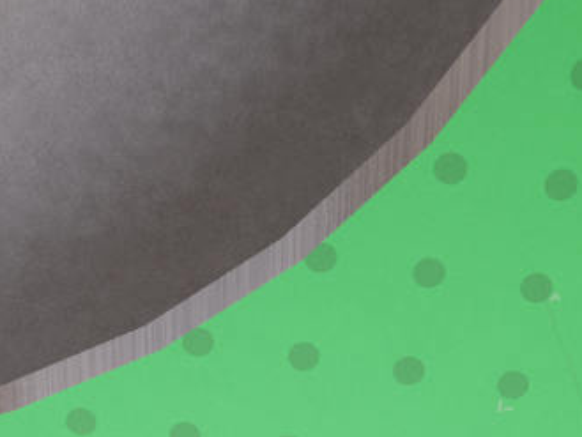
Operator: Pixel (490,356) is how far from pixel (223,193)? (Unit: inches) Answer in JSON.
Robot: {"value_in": 2.9}
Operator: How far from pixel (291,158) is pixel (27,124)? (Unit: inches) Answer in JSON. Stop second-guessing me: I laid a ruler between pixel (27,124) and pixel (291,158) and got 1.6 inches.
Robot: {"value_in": 1.6}
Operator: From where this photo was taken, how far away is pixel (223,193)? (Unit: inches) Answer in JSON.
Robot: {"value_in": 4.7}
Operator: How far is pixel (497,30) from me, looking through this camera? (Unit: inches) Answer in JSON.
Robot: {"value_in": 4.1}
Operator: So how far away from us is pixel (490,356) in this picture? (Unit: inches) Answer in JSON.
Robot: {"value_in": 7}
